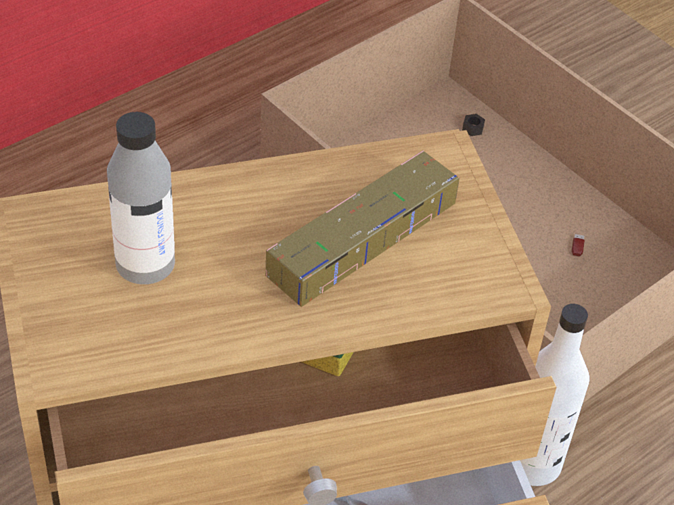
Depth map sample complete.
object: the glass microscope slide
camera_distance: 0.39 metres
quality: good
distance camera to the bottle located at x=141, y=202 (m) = 1.11
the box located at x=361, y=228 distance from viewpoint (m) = 1.194
